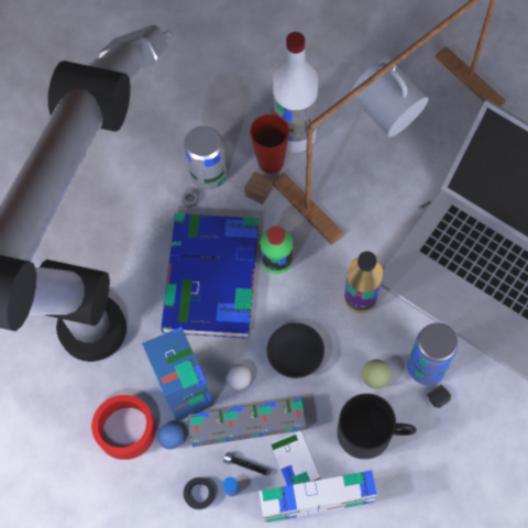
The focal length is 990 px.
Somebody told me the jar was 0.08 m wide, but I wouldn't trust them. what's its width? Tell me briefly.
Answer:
Probably around 0.06 m.
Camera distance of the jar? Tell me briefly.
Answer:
I'd estimate 1.54 m.
